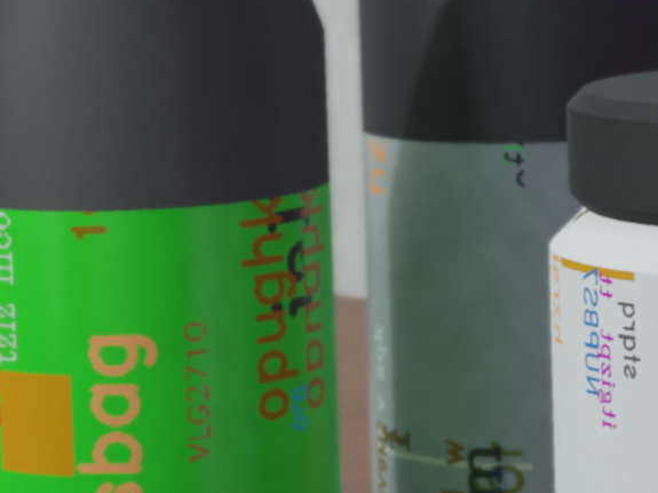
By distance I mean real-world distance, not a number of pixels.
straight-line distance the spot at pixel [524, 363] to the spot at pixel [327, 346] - 58 mm
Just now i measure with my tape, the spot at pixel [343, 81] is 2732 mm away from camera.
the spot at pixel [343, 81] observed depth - 2732 mm
